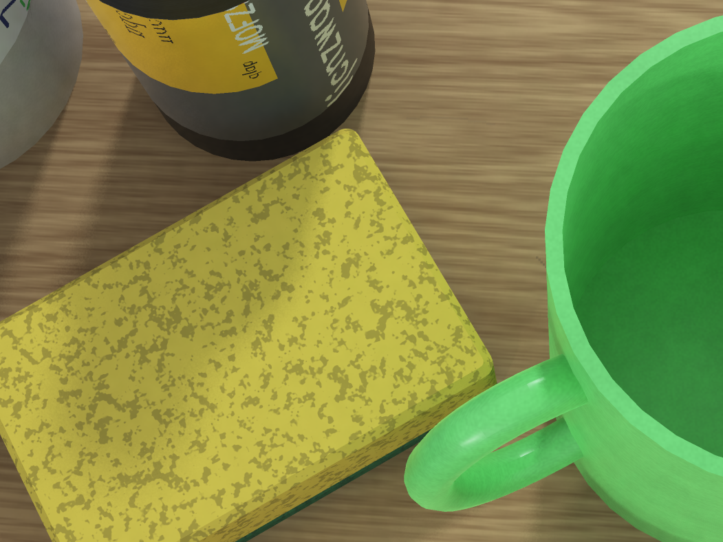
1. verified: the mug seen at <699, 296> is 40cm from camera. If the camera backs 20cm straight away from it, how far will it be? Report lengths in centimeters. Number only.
60
